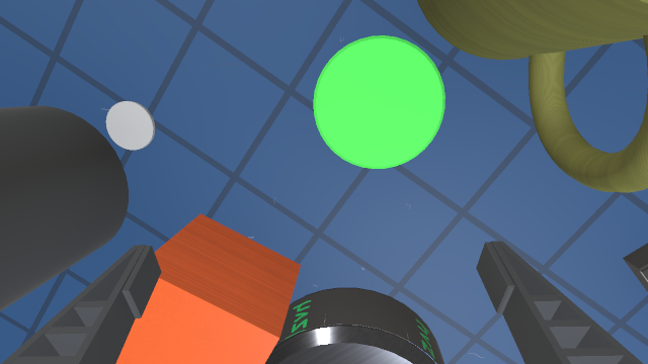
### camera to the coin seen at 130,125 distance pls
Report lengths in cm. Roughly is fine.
15 cm.

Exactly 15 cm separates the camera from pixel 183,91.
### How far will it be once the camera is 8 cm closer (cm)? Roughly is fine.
7 cm.

